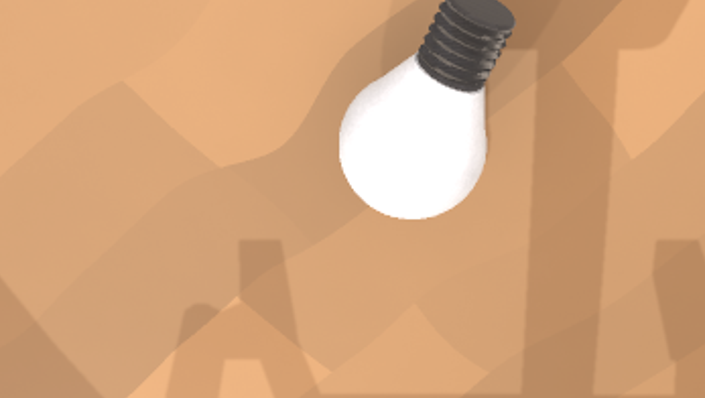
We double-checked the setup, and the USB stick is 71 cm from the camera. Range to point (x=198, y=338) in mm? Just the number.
331

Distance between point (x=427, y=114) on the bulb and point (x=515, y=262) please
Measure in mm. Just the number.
69

